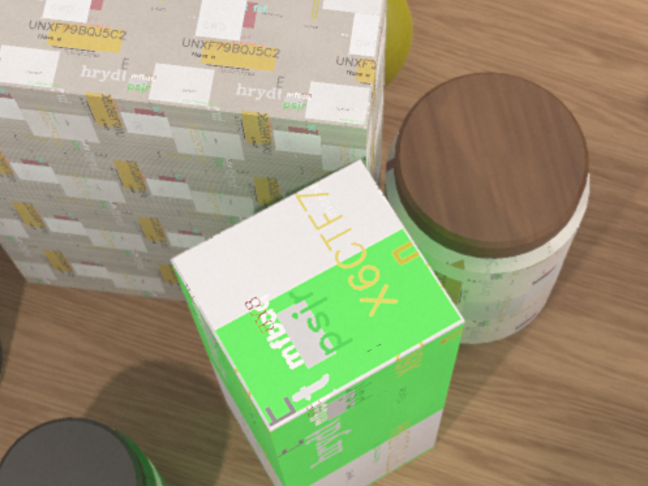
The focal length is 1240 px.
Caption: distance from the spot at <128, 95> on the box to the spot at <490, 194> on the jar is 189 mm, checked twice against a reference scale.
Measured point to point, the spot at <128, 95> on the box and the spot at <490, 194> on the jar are 189 mm apart.
